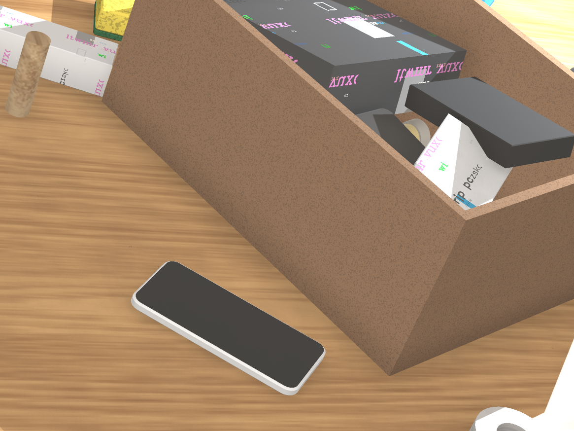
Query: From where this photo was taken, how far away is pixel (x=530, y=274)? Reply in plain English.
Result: Depth: 5.2 feet.
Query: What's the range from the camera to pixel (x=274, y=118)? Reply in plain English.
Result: Looks like 5 feet.
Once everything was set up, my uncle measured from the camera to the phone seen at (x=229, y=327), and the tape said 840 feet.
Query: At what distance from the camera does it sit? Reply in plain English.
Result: About 4.8 feet, going by the photo. Is 840 feet a typo?
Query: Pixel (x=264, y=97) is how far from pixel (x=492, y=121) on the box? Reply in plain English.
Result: It comes to 0.7 feet.
